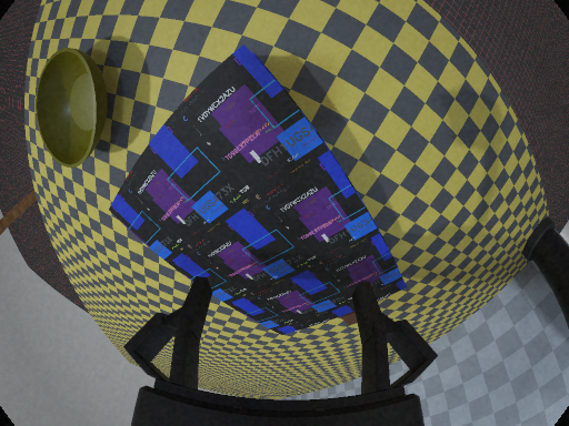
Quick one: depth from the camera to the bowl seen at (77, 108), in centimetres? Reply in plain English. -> Roughly 11 cm.
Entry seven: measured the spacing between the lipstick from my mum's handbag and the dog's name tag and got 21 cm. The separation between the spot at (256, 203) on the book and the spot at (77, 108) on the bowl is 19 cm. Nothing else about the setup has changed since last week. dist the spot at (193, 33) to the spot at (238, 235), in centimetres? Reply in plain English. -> 15 cm
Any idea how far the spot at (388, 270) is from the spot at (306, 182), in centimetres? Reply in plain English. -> 11 cm
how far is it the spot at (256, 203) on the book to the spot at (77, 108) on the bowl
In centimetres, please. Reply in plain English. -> 19 cm
